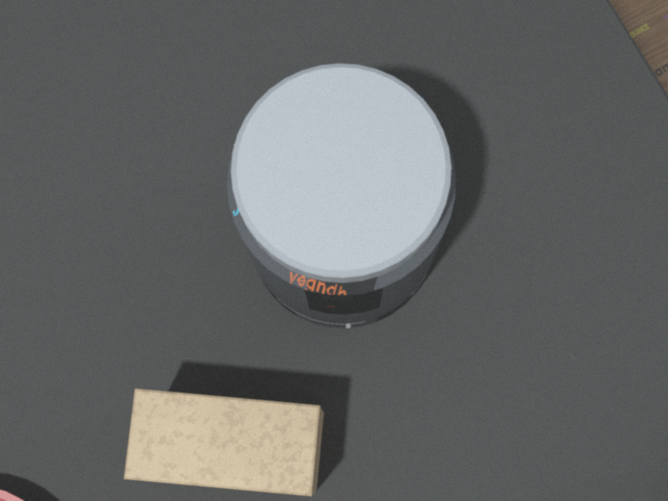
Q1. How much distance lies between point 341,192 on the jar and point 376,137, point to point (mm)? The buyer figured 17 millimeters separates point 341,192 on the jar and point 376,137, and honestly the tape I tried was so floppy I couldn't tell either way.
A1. ~22 millimeters.

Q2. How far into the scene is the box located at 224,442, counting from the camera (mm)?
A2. ~424 millimeters.

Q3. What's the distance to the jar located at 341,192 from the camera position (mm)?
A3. ~380 millimeters.

